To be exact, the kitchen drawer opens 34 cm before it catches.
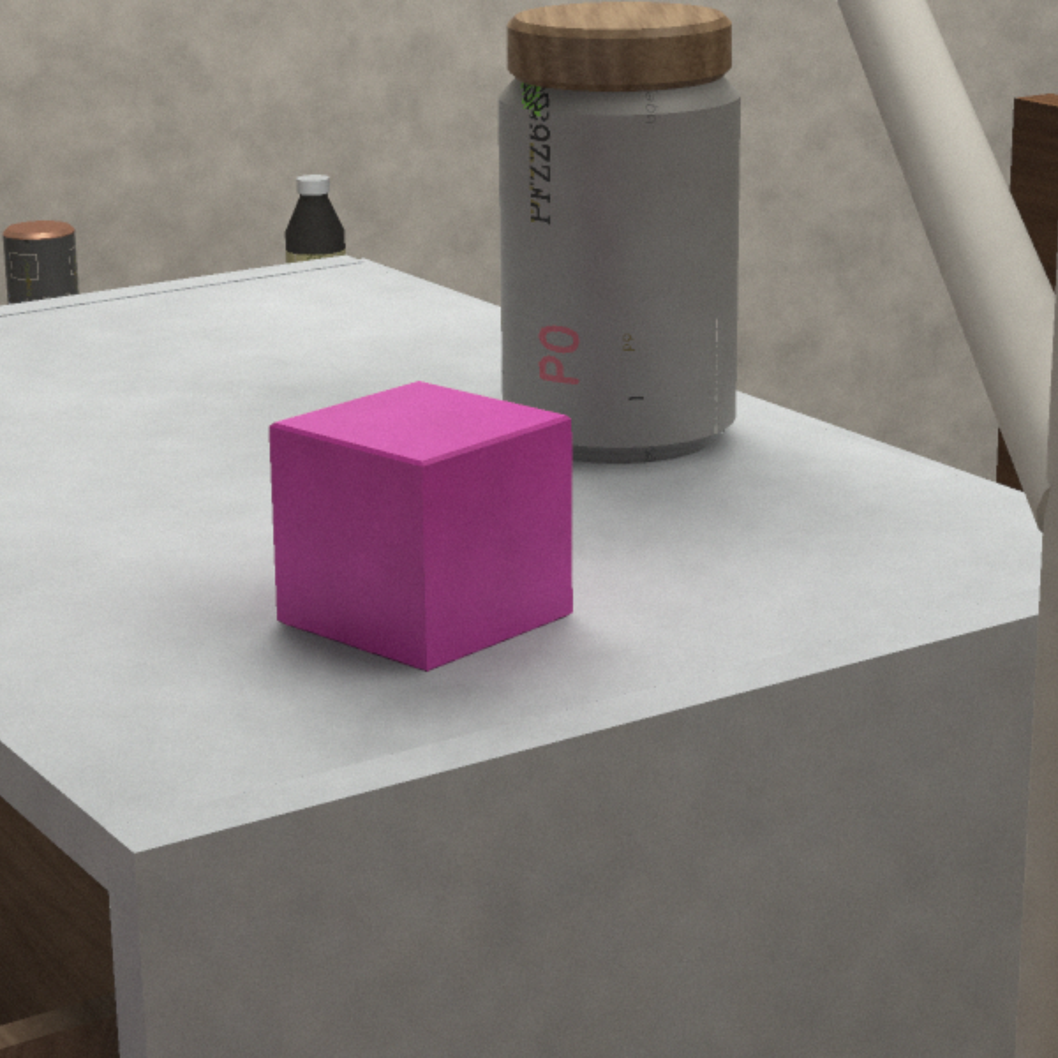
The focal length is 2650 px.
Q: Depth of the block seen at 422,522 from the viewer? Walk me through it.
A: Actual size: about 6.3 cm
Edge pixels: (274, 529), (572, 523)
Size in pixels = sqrt((572 - 274)^2 + (529 - 523)^2) = 298 px
Distance from the camera = focal length * actual size / size in pixels = 2650 * 6.3 / 298 = 56.0 cm
